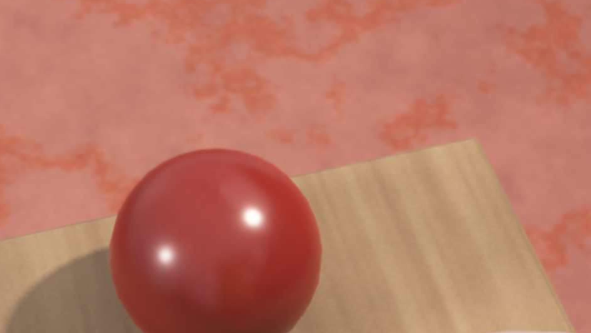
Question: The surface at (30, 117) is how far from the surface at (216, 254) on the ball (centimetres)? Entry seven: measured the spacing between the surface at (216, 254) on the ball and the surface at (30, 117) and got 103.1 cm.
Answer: 103.1 cm

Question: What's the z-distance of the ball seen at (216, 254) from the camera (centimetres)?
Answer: 22.1 cm

